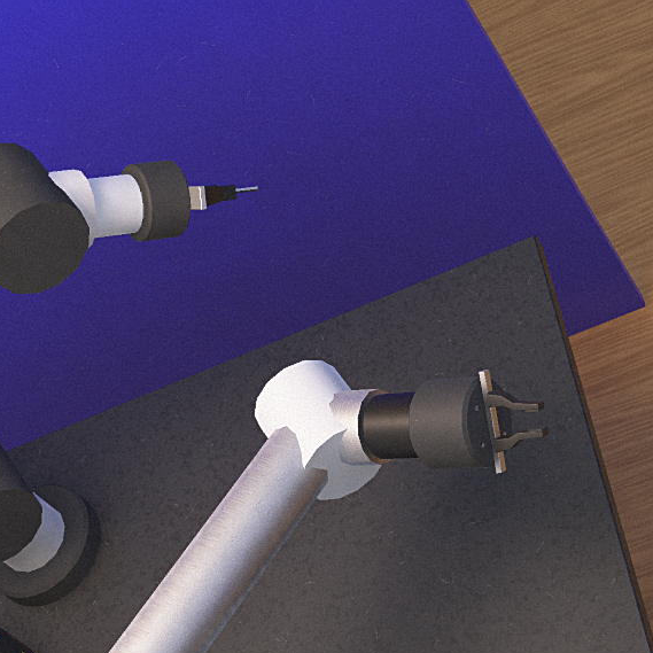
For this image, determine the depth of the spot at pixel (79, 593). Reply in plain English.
7 ft.
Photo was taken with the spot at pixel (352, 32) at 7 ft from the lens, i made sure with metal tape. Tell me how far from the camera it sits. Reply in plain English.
You said it's 7 ft.
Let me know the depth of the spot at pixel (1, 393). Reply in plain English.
8 ft from the camera.
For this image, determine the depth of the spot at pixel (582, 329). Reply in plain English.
The depth is 9 ft.
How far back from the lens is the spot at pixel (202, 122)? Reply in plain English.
7 ft.
